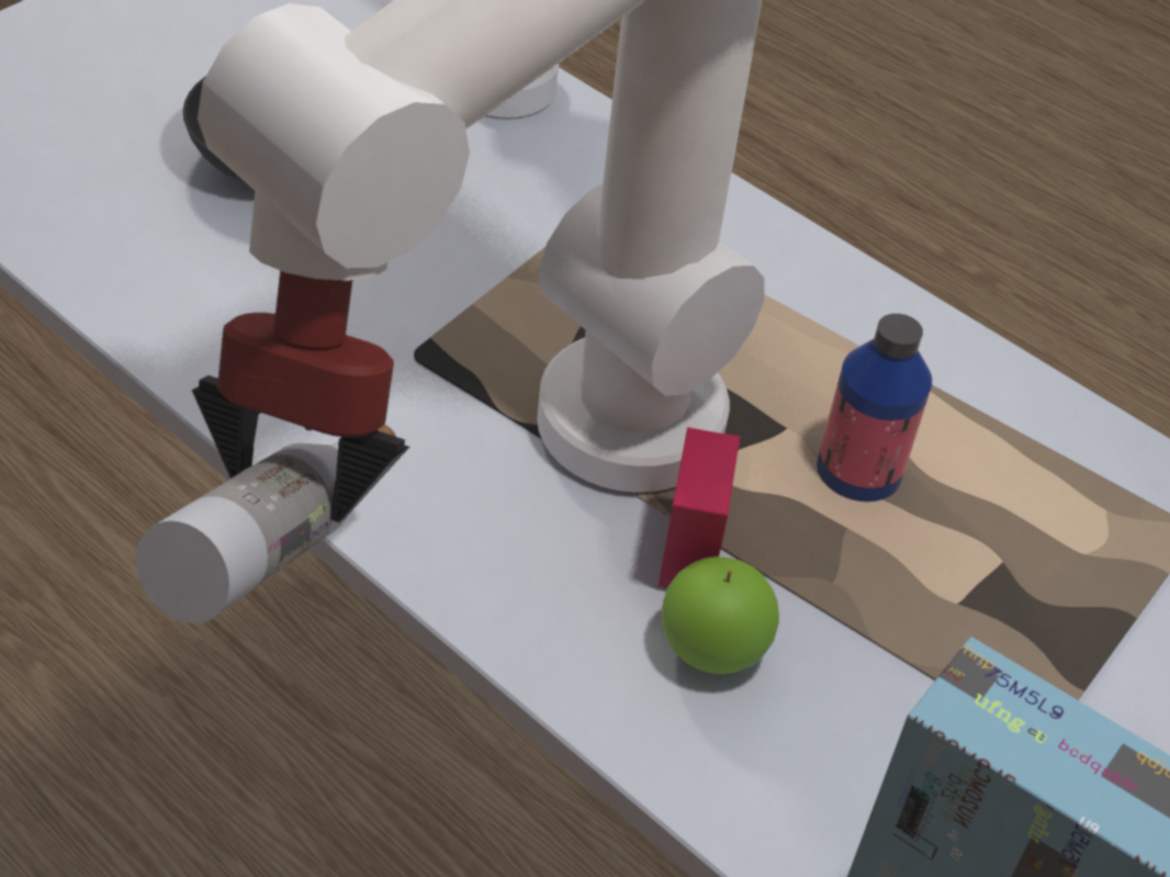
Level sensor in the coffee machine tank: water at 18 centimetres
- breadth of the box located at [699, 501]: 3.5 centimetres
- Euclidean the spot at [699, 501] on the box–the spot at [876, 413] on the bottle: 14.8 centimetres
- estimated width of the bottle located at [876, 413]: 6 centimetres
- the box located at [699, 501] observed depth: 114.5 centimetres
